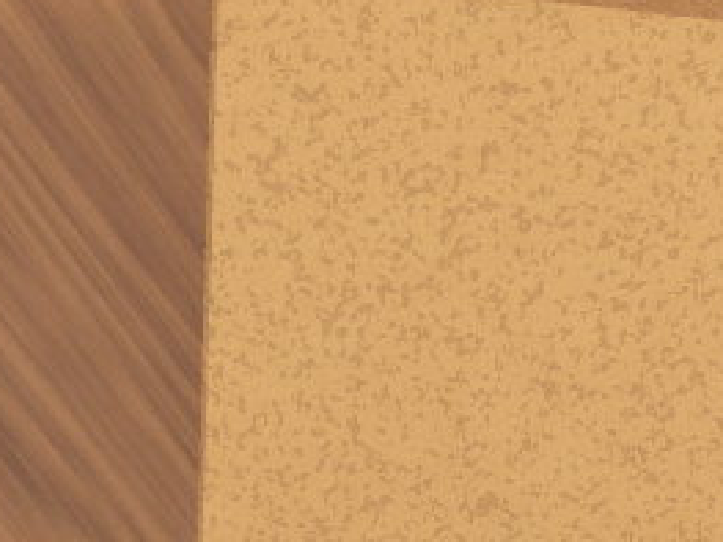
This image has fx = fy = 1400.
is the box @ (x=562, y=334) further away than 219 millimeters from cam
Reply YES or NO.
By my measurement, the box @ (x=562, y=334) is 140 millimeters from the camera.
NO
